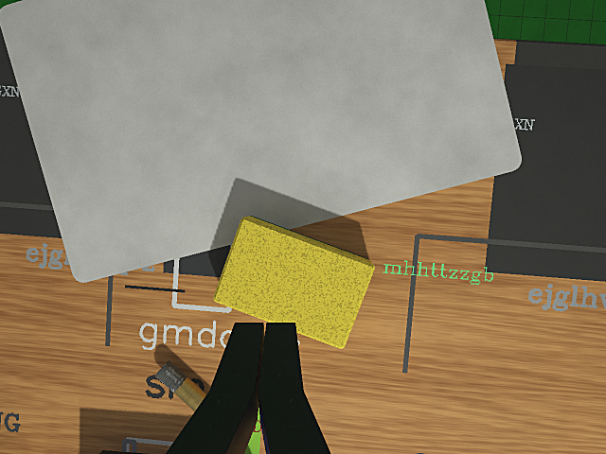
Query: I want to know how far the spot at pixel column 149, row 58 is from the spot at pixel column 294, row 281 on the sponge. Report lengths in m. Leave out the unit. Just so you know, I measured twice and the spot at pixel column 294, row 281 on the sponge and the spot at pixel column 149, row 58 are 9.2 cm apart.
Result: 0.092
